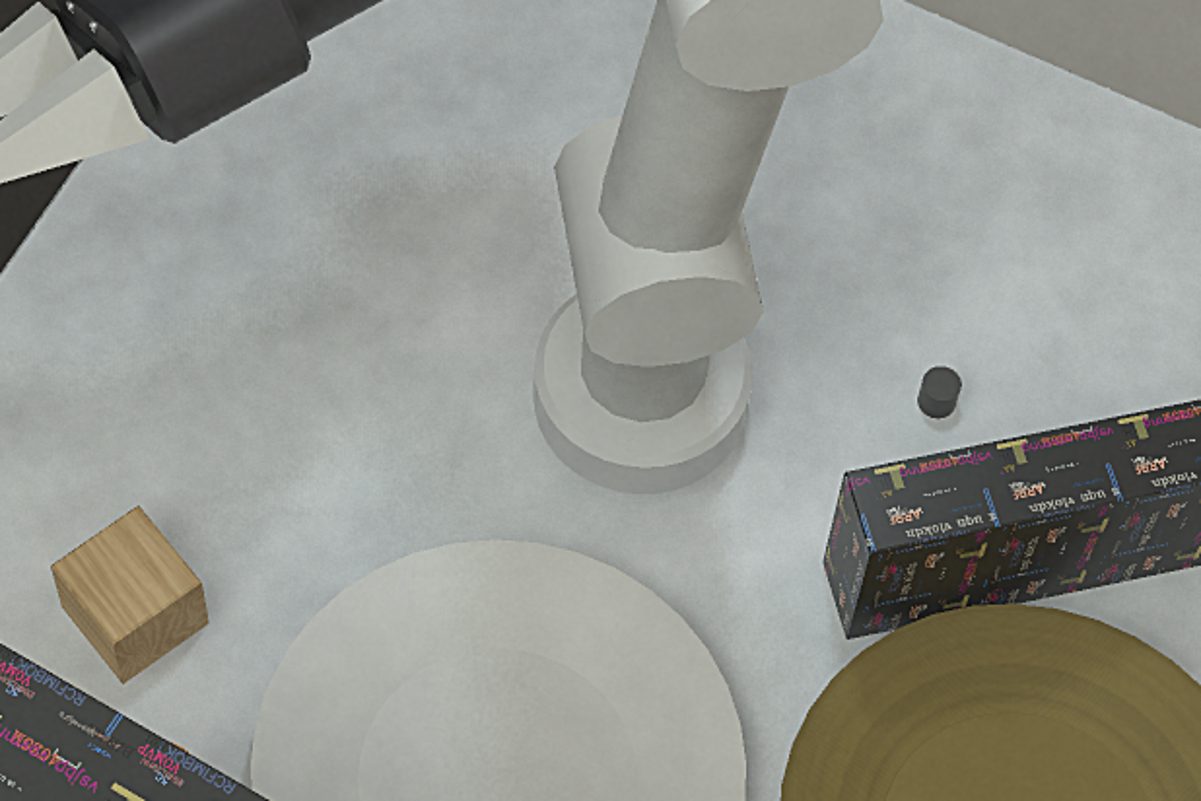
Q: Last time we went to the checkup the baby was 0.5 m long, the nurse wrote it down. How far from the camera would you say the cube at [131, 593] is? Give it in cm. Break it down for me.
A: True span ≈ 5.4 cm
Edges: (80, 629), (180, 558)
Apparent span = √((180 - 80)² + (629 - 558)²) = 123 px
Focal length ≈ 3170 px
Depth = focal length · true span / apparent span = 3170 · 5.4 / 123 = 139.2 cm
